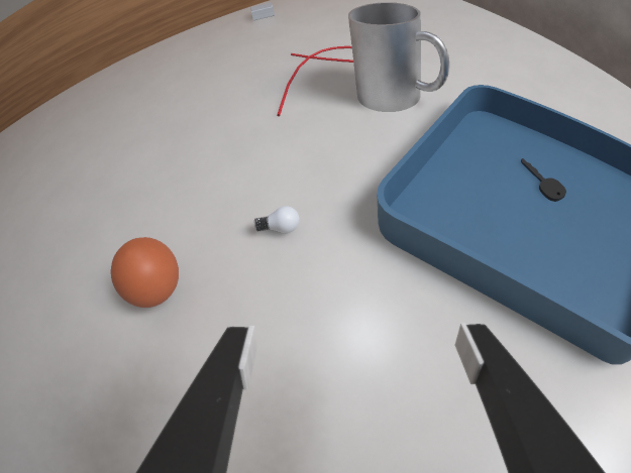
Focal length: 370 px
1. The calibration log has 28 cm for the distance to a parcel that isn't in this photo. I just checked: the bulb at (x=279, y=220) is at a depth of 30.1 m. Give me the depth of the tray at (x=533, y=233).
27.2 cm
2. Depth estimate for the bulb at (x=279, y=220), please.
It looks closer to 30.1 cm, so I'd double-check that 30.1 m.
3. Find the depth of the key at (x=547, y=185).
29.4 cm
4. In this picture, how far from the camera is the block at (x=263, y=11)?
65 cm
